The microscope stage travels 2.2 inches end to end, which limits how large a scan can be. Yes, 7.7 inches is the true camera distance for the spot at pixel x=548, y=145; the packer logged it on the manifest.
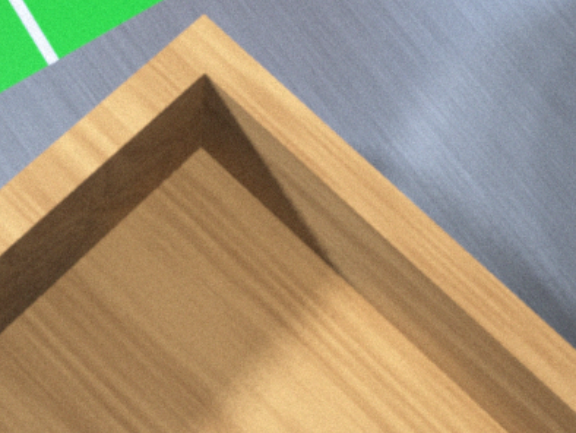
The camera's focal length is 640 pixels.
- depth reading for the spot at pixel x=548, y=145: 7.7 inches.
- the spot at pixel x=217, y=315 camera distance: 6.4 inches.
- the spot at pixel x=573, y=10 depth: 8.3 inches.
